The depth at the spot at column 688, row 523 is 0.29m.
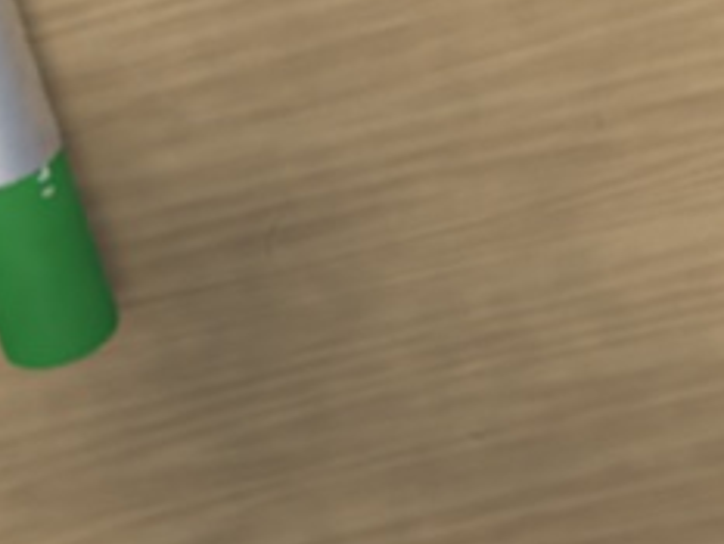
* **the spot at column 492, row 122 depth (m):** 0.24
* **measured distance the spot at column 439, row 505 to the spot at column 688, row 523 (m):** 0.05
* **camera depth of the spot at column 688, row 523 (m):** 0.29
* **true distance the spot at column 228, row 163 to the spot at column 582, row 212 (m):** 0.06
